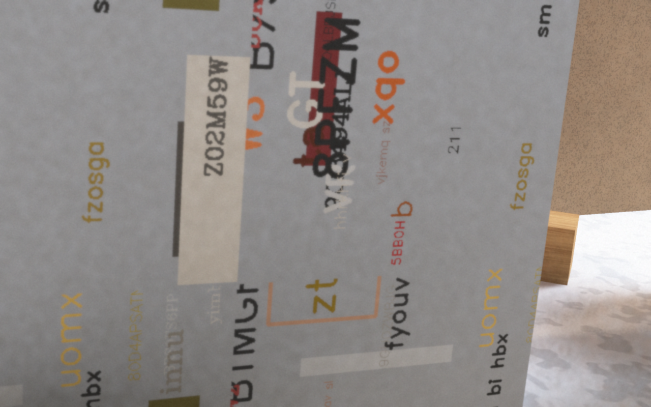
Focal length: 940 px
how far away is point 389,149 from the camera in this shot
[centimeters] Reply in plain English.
18.1 centimetres.
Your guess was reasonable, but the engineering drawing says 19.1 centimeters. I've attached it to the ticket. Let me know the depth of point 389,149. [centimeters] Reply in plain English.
The depth is 19.1 centimetres.
